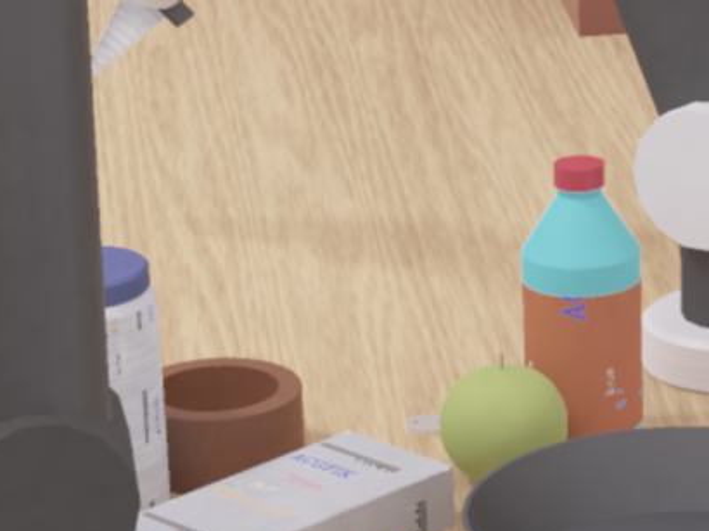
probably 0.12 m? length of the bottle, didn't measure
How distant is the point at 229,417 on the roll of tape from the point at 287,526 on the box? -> Roughly 0.15 m.
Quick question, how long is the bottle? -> I'd put the bottle at 0.16 m.
